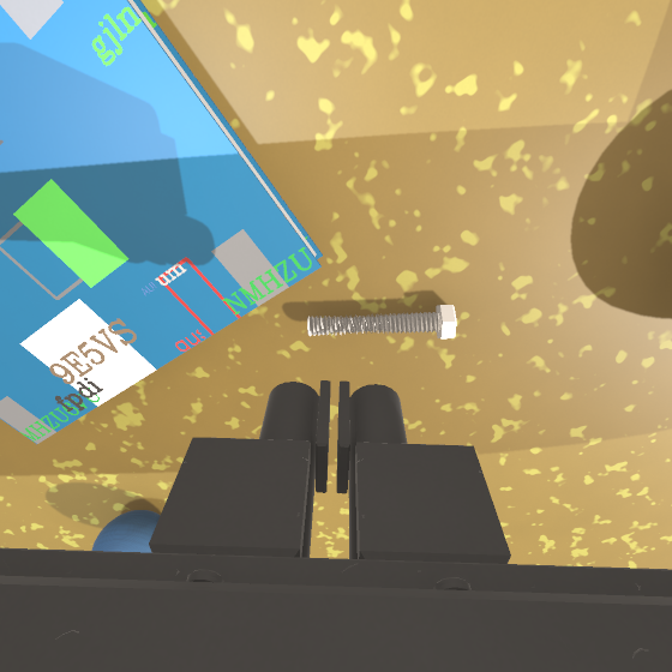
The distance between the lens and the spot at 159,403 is 192 millimeters.
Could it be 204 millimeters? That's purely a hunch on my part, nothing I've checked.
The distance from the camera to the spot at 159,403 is 192 millimeters.
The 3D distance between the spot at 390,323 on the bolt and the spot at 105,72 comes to 115 millimeters.
